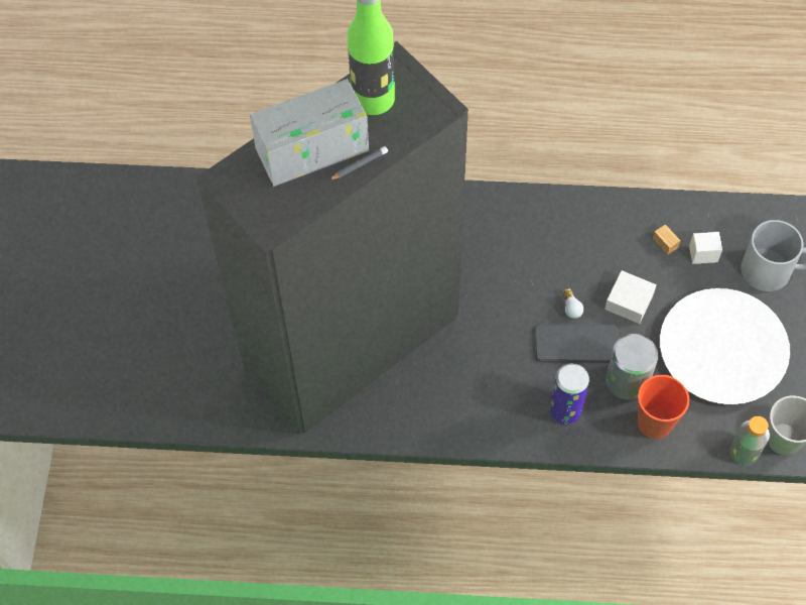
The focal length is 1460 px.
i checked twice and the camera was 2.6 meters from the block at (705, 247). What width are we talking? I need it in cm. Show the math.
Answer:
Depth ≈ 260.0 cm (from the question)
Endpoints: (690, 249), (720, 246)
Size in pixels = √((720 - 690)² + (249 - 246)²) = 30 px
True size = depth · size in pixels / focal length = 260.0 · 30 / 1460 = 5.3 cm
